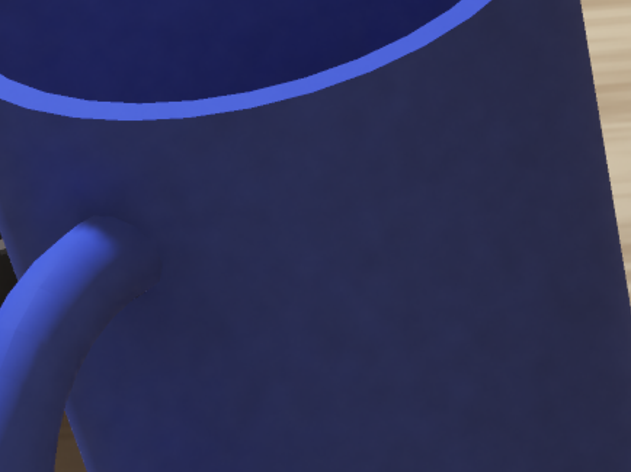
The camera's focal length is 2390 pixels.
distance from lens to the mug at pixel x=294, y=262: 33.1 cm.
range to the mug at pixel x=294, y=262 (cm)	33.1
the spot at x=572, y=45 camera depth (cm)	34.9
